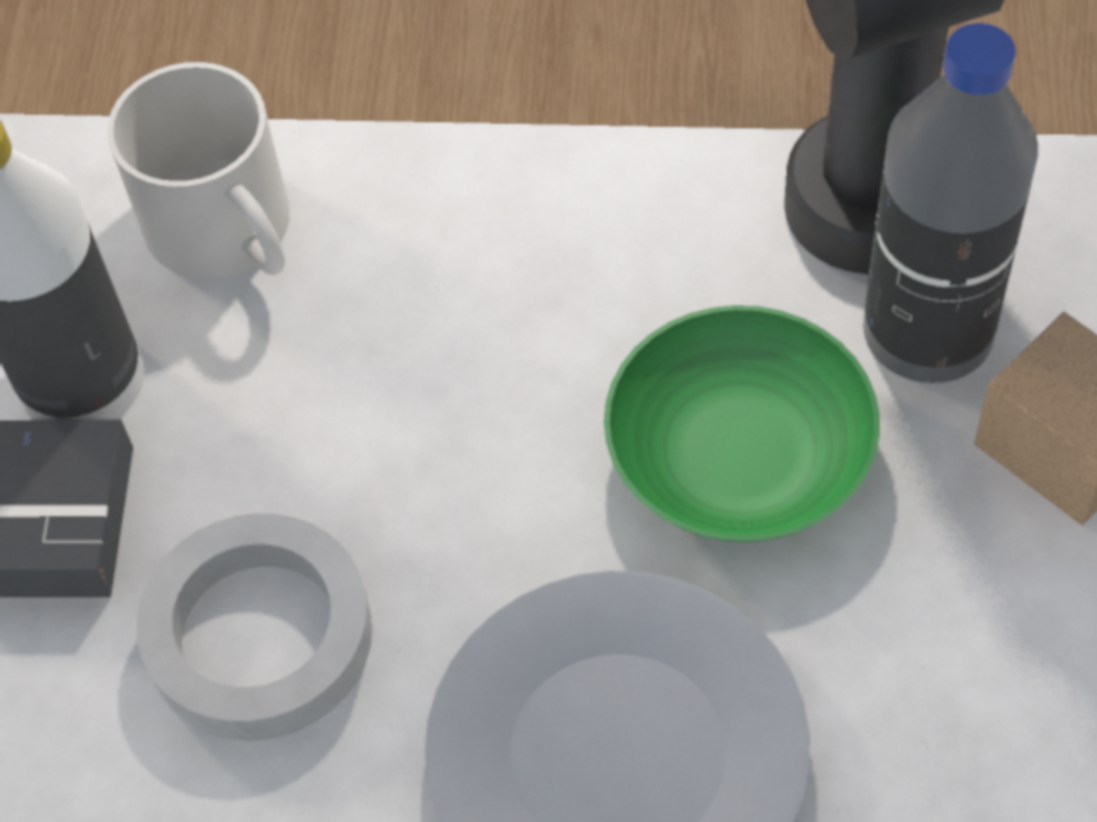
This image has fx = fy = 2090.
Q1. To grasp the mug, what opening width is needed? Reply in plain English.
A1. Approximately 7.9 cm.

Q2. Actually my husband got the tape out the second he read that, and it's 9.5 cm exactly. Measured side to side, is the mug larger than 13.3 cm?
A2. no

